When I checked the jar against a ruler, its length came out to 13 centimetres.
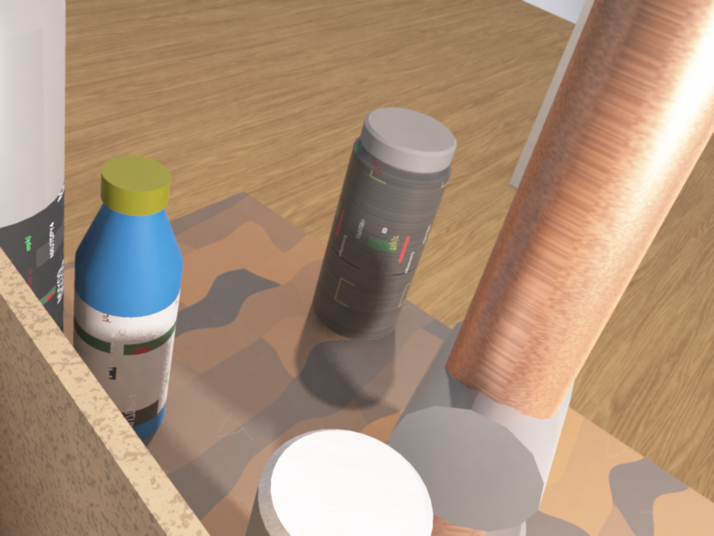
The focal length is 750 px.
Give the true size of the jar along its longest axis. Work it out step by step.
True size ≈ 13.0 cm (your figure)
So the length is 13.0 cm.
